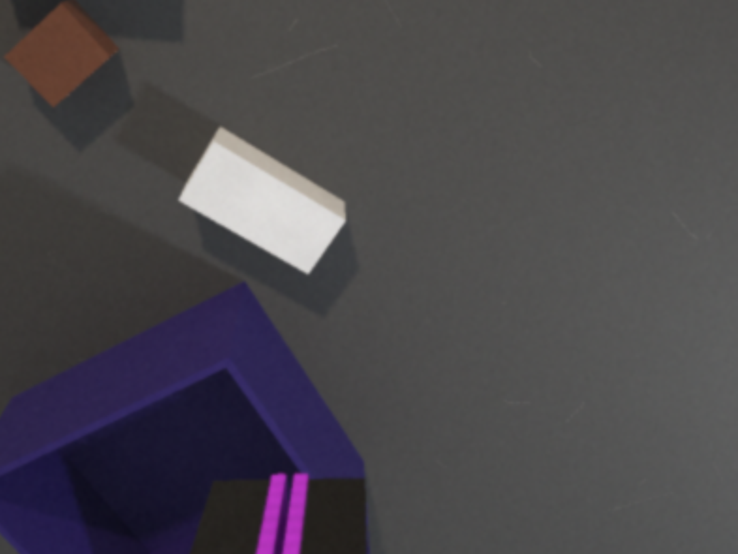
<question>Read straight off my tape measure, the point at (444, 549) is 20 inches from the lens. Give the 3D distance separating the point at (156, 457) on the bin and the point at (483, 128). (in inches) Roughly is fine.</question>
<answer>Straight line: 10 inches.</answer>
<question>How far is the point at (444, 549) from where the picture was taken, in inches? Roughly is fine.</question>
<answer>The camera is 20 inches from the point at (444, 549).</answer>
